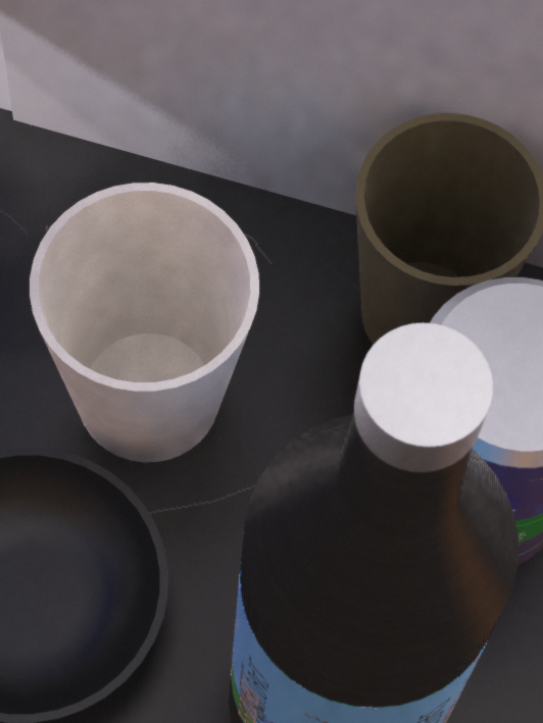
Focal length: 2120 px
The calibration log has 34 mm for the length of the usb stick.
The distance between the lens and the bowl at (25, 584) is 763 mm.
